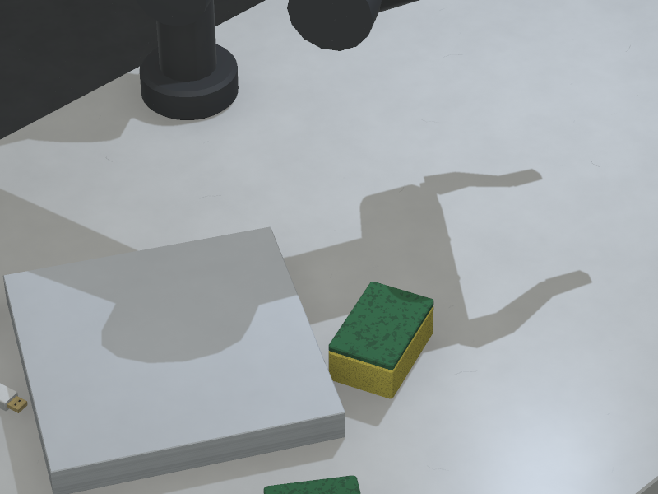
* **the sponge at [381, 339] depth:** 1.71 meters.
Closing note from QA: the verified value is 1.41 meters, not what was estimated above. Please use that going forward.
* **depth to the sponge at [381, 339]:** 1.41 meters.
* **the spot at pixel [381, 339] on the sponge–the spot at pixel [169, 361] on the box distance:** 0.15 meters.
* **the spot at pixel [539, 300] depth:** 1.49 meters.
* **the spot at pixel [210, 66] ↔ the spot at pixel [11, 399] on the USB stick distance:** 0.37 meters.
